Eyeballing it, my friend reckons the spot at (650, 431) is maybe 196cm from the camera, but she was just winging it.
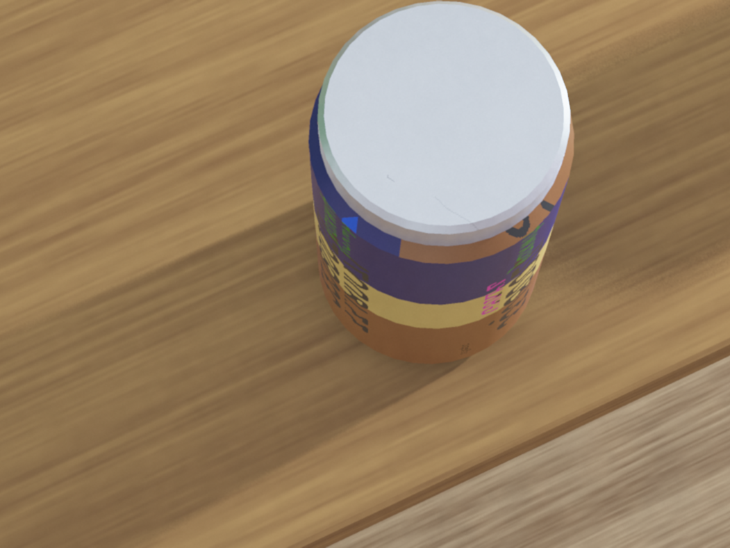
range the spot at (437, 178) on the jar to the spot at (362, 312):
10cm
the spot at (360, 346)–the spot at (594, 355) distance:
9cm
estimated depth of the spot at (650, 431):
155cm
